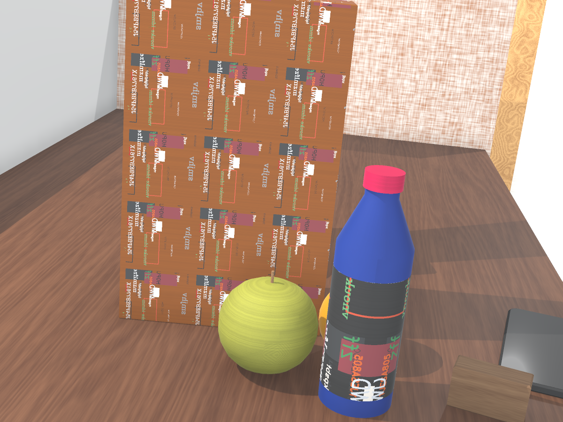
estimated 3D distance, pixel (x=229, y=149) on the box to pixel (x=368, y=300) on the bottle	18.9 cm.
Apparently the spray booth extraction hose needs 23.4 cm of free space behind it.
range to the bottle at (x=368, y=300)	56.7 cm.
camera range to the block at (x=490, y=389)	60.7 cm.
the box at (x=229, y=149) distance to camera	66.6 cm.
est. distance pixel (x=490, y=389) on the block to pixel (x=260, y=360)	18.3 cm.
